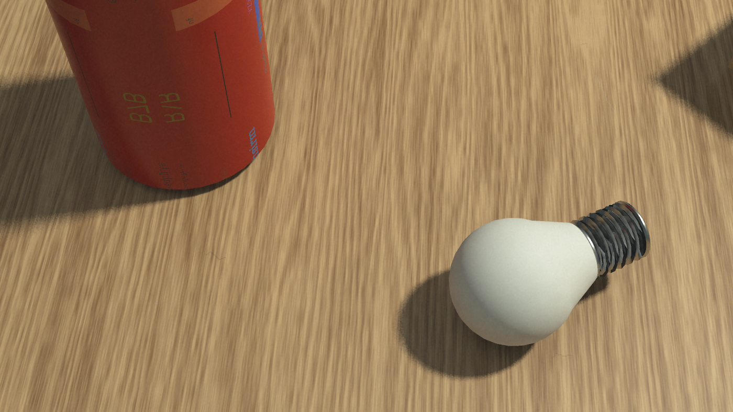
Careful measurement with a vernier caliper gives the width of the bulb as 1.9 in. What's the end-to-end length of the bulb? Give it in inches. 3.4 in end to end.
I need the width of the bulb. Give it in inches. According to the information above, 1.9 in.
